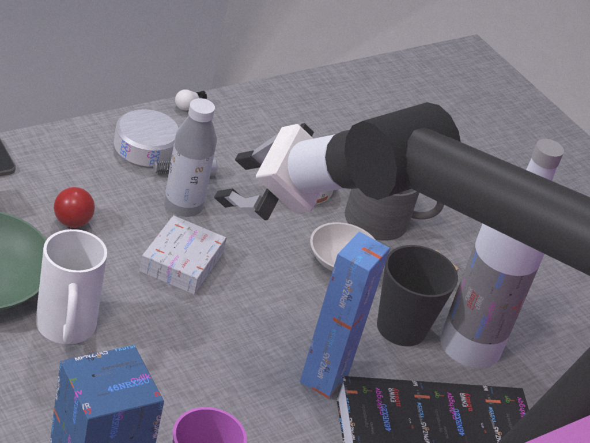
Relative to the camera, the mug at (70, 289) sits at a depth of 4.7 feet.
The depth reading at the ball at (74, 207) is 5.3 feet.
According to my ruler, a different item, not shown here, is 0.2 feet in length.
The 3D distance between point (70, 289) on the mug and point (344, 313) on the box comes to 0.9 feet.
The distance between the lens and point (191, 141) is 5.4 feet.
